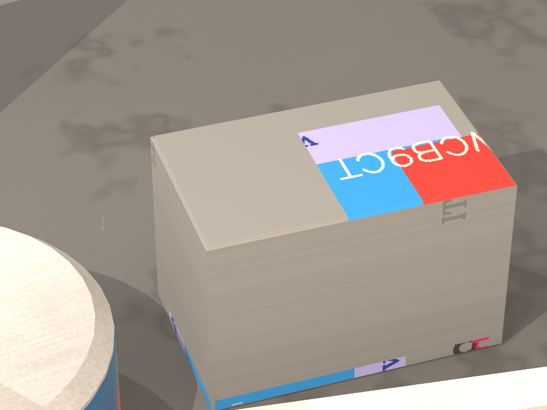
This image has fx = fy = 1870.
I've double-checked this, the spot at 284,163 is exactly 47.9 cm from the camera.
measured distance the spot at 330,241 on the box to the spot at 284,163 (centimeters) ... 2.7
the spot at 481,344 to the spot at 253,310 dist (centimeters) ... 7.1
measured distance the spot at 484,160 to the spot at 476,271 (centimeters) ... 3
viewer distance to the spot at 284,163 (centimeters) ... 47.9
